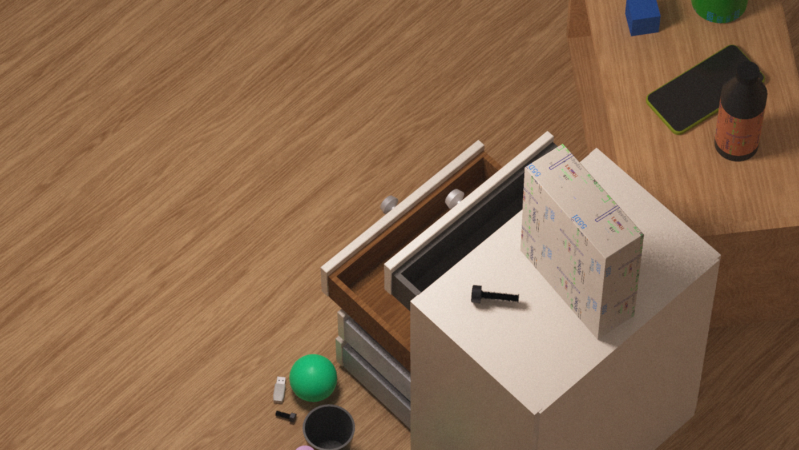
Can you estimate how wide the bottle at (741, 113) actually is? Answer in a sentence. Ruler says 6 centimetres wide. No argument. The physical width of the bottle at (741, 113) comes out to 6 centimetres.
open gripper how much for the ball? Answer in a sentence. The physical width of the ball comes out to 7 centimetres.
